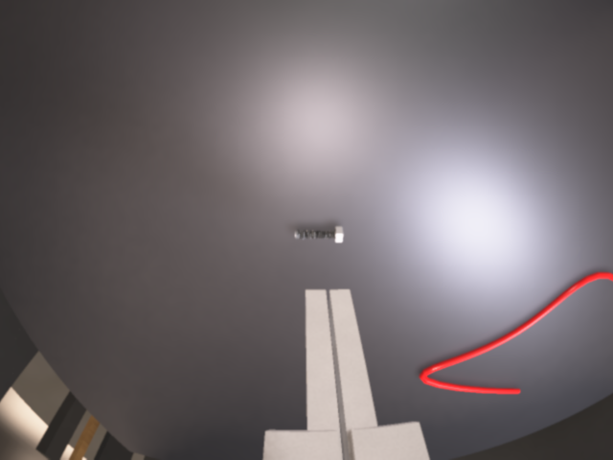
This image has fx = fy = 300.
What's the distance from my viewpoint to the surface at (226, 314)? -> It's about 222 mm away.
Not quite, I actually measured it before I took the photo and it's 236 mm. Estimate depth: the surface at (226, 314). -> It's 236 mm away.
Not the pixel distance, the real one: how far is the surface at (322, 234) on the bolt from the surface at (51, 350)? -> 427 mm
